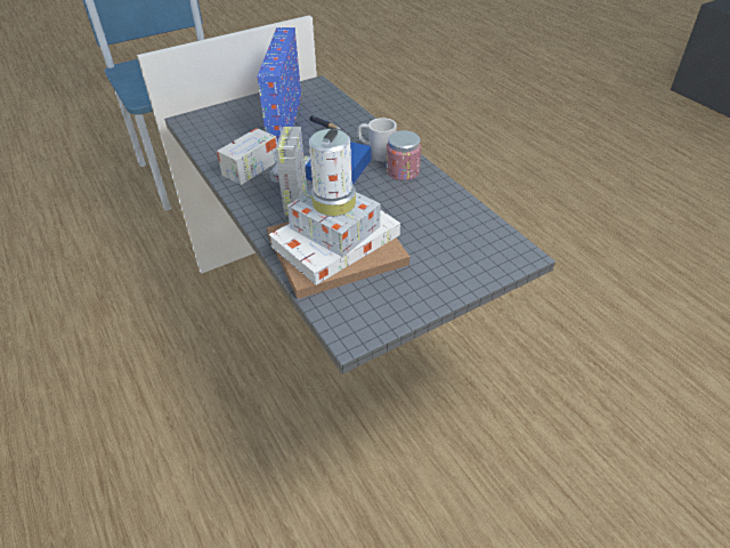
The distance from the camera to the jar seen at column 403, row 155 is 135.4 cm.
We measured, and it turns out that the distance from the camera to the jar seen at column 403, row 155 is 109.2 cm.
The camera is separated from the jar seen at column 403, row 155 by 109.2 cm.
